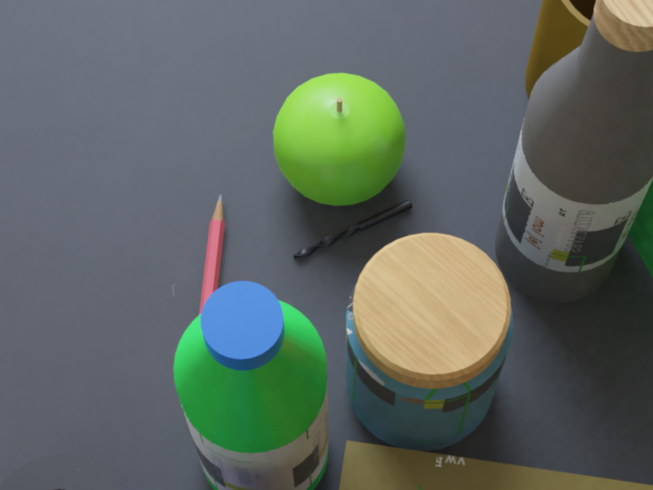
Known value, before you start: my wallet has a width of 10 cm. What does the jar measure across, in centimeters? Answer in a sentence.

The jar measures 6.9 cm across.

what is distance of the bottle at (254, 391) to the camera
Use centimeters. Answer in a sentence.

The depth at the bottle at (254, 391) is 54.8 cm.

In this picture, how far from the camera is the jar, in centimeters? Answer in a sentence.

The camera sees the jar at a depth of 59.9 cm.

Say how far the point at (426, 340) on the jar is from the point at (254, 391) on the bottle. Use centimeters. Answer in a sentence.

Going straight from the point at (426, 340) on the jar to the point at (254, 391) on the bottle covers 8.7 cm.

